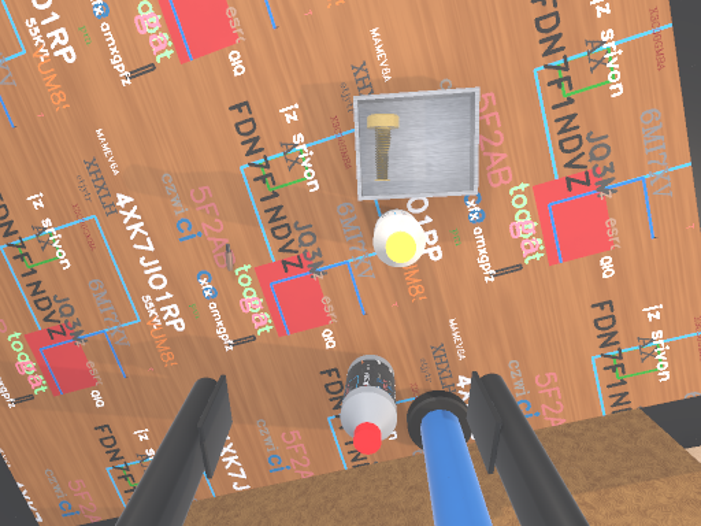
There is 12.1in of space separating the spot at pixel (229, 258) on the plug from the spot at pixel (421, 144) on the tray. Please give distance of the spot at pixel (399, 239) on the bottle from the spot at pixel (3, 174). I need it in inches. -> 23.1in
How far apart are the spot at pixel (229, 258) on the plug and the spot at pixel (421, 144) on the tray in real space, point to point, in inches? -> 12.1in
